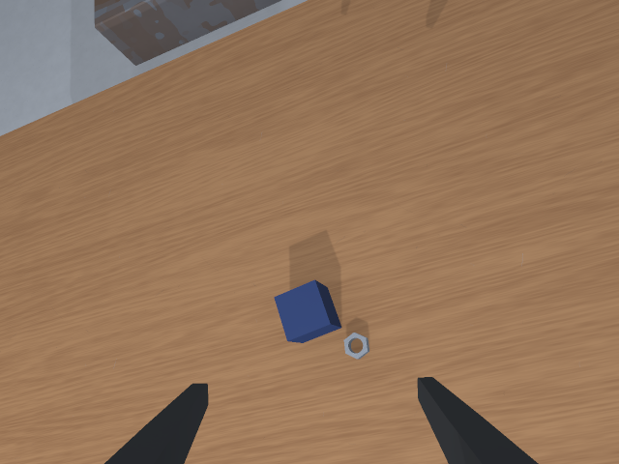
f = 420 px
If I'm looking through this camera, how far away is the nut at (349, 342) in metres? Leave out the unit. 0.36
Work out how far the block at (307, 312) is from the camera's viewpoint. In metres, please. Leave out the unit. 0.346
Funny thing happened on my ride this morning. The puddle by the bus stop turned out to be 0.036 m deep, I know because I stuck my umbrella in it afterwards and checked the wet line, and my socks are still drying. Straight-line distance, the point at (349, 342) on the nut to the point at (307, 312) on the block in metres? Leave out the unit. 0.049
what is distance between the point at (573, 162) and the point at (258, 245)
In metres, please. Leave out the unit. 0.291
